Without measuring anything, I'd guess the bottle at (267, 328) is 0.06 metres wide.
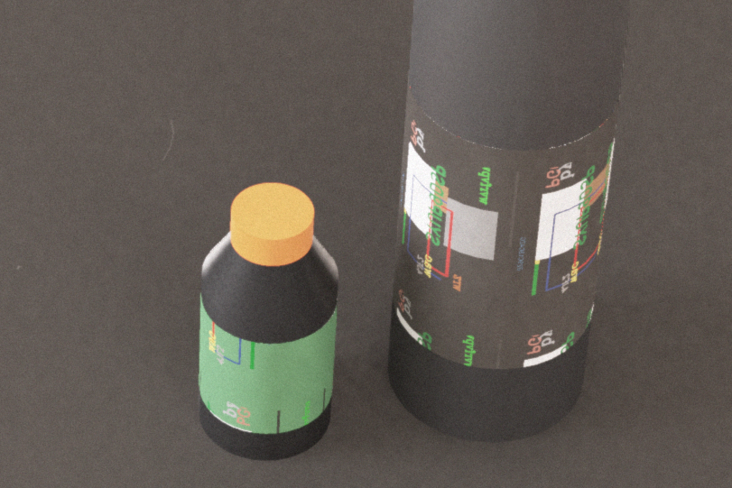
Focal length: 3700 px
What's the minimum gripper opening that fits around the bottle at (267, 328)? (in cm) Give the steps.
Depth ≈ 136.2 cm
Endpoints: (200, 319), (335, 324)
Span in pixels = √((335 - 200)² + (324 - 319)²) = 135 px
True span = depth · span in pixels / focal length = 136.2 · 135 / 3700 = 5.0 cm
